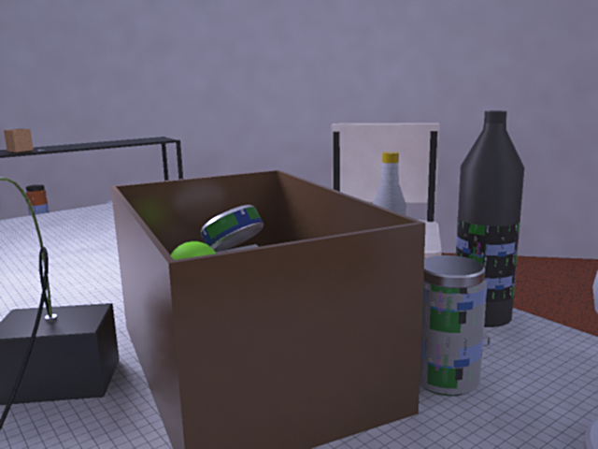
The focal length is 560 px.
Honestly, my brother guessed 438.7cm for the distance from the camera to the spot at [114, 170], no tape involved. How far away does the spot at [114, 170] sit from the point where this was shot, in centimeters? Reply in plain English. The depth is 361.1cm.
